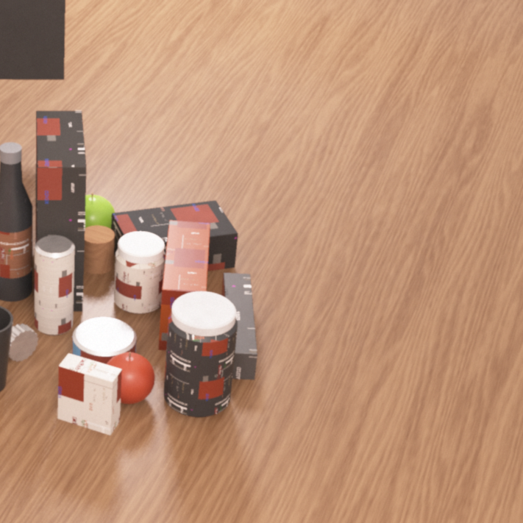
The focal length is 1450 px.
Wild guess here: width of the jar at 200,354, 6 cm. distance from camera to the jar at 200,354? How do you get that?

Physical size ≈ 8.5 cm
Edge pixels: (166, 351), (234, 357)
Apparent size = sqrt((234 - 166)^2 + (357 - 351)^2) = 68 px
Depth = focal length * physical size / apparent size = 1450 * 8.5 / 68 = 181.2 cm
